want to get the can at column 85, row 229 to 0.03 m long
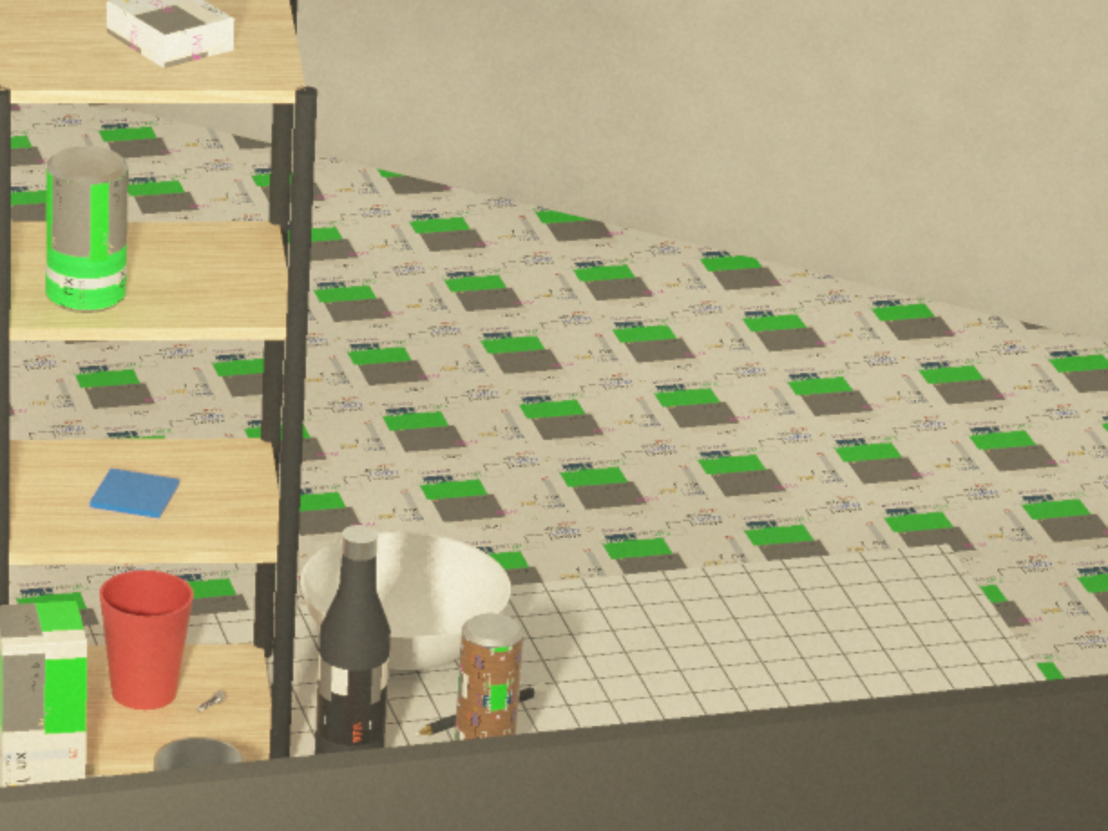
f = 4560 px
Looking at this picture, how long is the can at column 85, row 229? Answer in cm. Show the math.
Distance ≈ 369.1 cm
Edge pixels: (86, 147), (86, 312)
Size in the image = 312 − 147 = 165 px
Real size = distance × size in the image / focal length = 369.1 × 165 / 4560 = 13.4 cm
